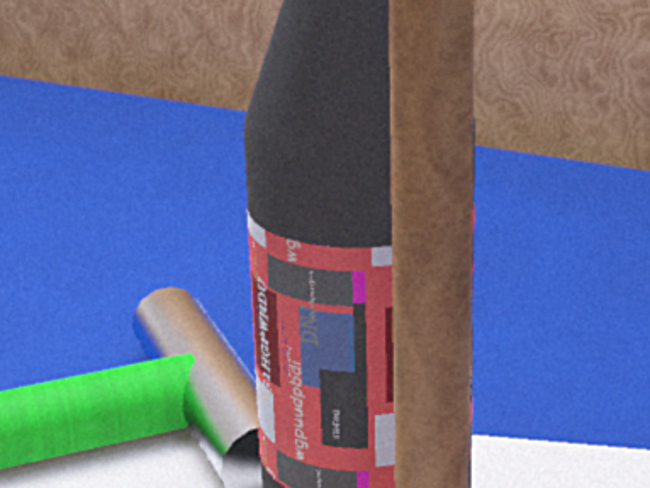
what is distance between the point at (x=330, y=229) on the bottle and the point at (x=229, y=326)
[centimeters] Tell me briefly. Roughly 22.7 cm.
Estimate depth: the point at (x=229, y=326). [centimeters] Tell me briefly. Roughly 58 cm from the viewpoint.
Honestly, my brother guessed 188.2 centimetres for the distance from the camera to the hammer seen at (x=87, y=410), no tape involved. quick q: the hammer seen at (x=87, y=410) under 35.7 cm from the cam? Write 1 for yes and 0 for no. 0
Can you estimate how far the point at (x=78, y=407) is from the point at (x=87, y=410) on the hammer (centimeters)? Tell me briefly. That's roughly 0.3 cm.
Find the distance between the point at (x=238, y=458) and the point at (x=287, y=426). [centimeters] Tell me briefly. Looks like 7.1 cm.
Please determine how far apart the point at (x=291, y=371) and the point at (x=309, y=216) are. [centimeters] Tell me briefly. Around 4.6 cm.
